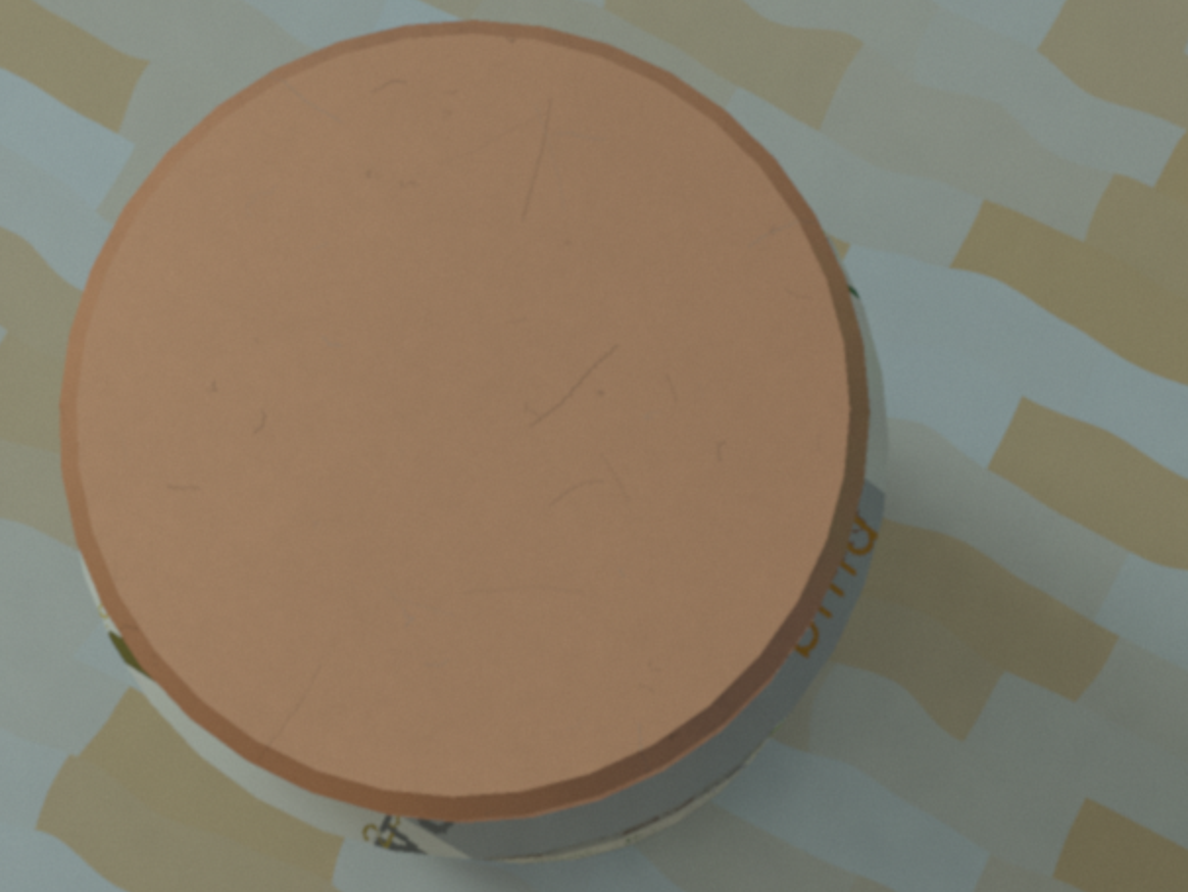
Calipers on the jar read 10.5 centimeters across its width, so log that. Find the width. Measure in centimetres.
10.5
